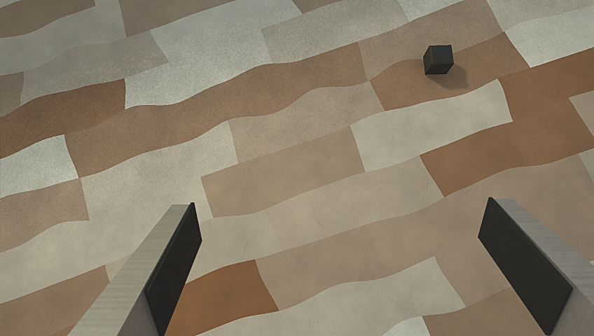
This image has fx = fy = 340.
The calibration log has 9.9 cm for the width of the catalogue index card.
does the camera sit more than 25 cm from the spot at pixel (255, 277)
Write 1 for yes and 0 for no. 1
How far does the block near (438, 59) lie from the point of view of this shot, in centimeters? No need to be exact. 33
